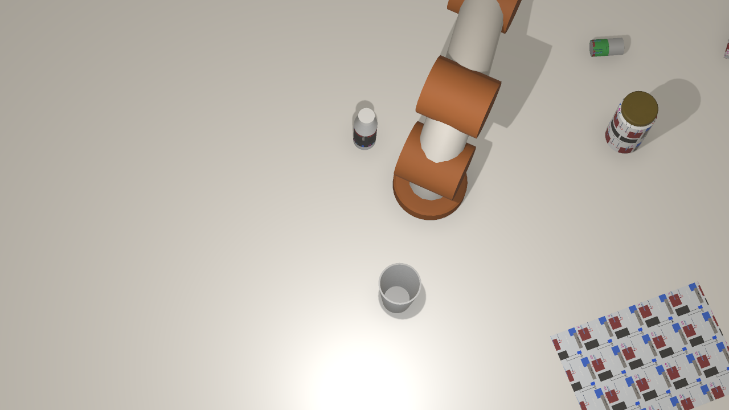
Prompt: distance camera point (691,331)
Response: 2.46m.

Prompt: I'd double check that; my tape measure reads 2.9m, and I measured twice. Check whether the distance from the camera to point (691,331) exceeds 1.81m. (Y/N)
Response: Y.

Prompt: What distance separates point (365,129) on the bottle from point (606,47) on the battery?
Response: 0.6m.

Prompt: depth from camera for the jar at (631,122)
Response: 2.86m.

